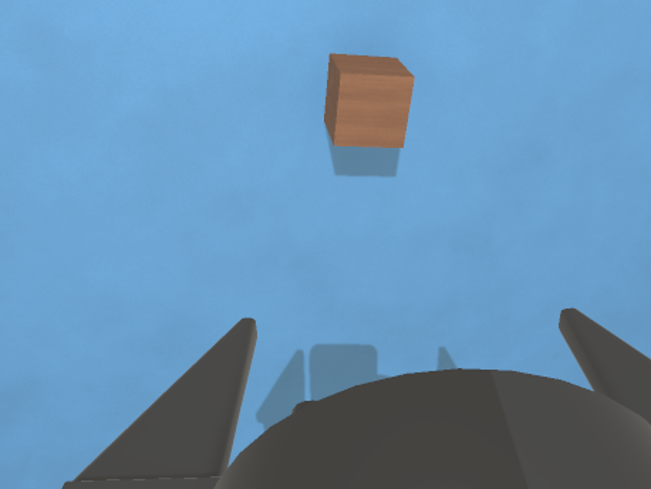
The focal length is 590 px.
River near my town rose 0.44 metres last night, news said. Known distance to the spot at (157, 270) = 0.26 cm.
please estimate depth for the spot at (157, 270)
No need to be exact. That 0.26 cm doesn't fit this picture. I'd estimate 0.26 metres.
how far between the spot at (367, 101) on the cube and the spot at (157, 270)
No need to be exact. ~0.12 metres
